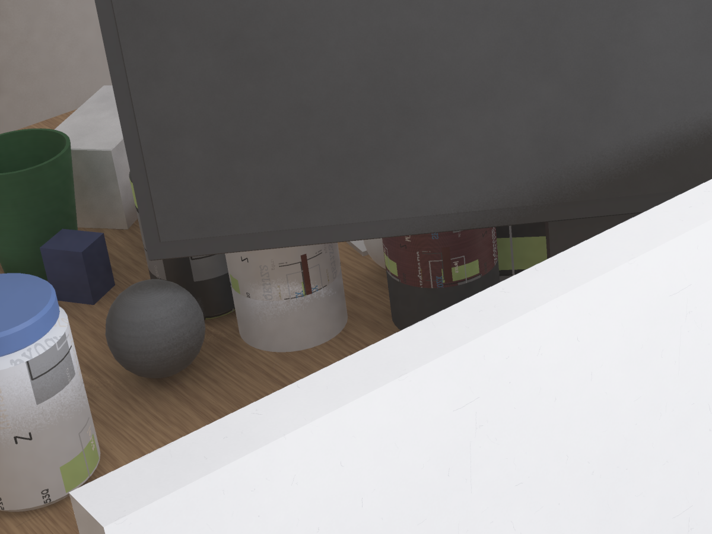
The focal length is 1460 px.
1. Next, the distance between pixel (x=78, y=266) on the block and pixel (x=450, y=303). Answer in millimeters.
~282 mm
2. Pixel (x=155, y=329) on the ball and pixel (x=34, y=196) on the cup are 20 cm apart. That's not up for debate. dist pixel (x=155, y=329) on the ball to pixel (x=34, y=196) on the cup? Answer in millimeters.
I get 200 mm.
